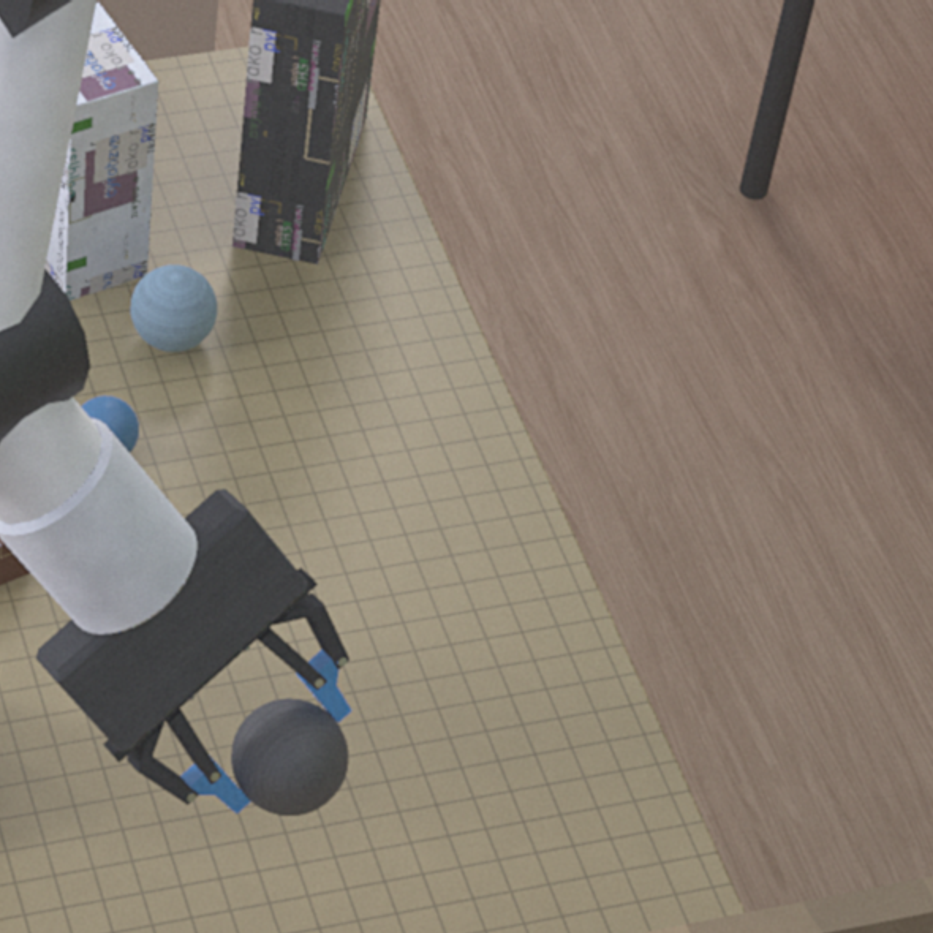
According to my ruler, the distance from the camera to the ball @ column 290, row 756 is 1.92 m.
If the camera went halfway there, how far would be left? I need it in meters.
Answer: 0.96 m
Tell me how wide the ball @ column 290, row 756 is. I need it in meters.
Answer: Around 0.07 m
